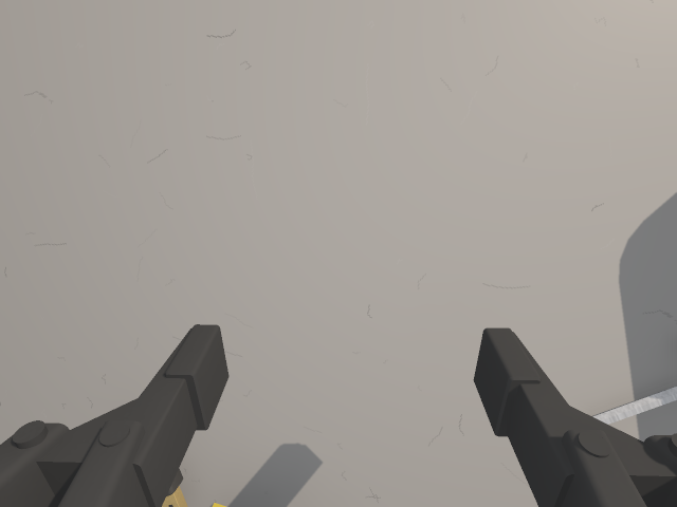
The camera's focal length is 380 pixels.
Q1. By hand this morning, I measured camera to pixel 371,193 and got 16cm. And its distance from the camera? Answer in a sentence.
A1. The z-distance from the camera to pixel 371,193 is 16cm.

